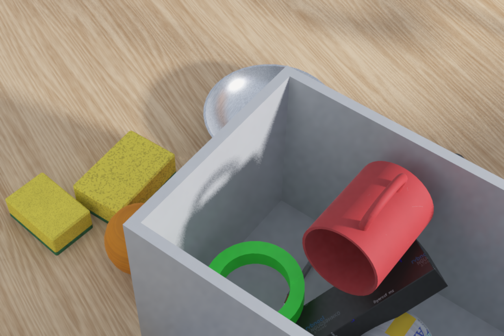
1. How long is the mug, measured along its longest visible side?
135 millimetres
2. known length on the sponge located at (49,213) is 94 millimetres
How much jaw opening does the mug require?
83 millimetres
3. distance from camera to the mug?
818 millimetres
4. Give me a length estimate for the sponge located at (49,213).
94 millimetres
